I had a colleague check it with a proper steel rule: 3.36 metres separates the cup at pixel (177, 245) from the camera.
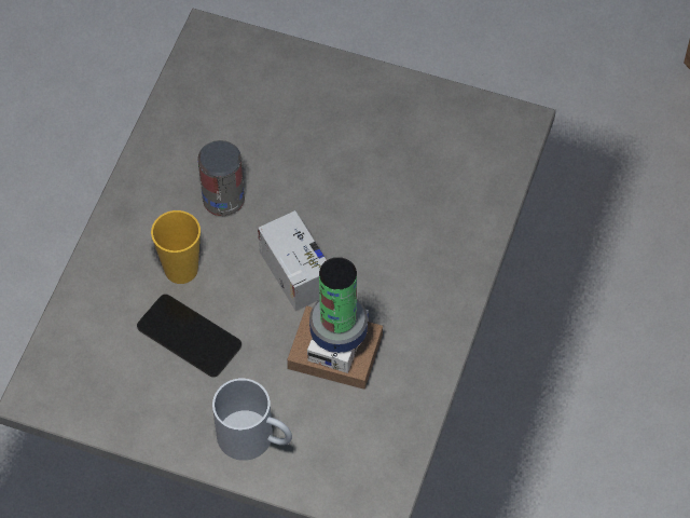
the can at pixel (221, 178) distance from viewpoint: 3.32 metres.
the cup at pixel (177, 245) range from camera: 3.36 metres.
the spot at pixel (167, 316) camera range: 3.32 metres.
